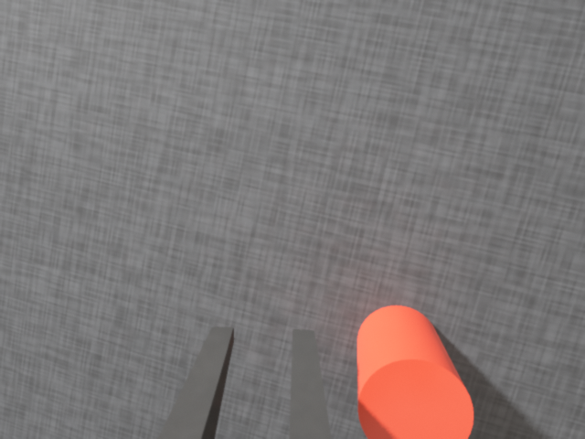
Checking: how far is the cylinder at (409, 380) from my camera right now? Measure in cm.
11.2 cm from the camera.
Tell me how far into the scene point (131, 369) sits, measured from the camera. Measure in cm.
That's 18.1 cm.
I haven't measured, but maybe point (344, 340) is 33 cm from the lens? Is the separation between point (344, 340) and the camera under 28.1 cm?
yep
